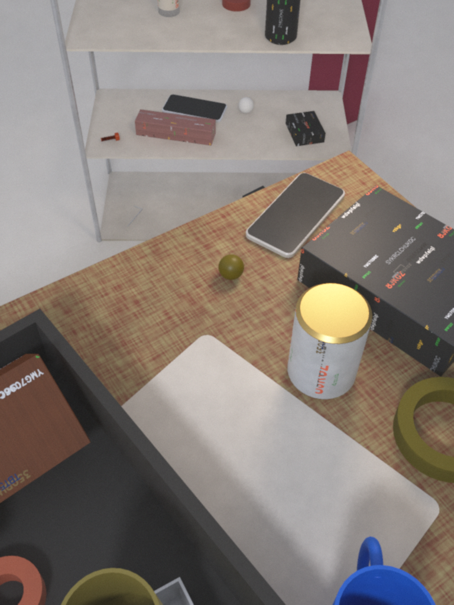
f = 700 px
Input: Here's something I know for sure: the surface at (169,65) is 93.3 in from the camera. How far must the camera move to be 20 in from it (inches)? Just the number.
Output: 73.3
